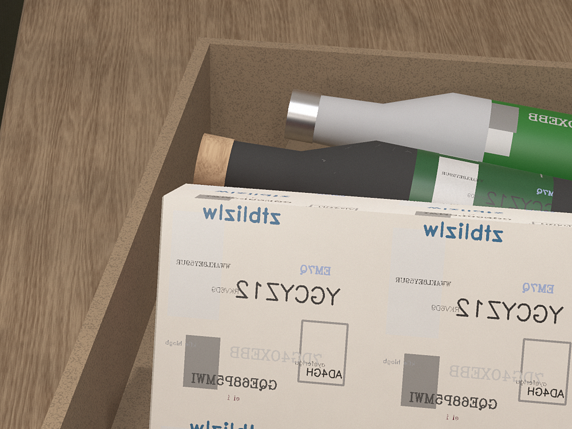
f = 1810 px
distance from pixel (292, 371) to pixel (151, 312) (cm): 27.2
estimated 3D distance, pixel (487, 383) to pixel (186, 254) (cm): 13.6
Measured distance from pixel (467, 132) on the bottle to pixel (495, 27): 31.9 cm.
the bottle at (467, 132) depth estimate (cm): 100.1
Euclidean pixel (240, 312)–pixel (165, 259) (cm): 3.7
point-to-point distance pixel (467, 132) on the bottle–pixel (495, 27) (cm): 31.9
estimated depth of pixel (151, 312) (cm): 97.9
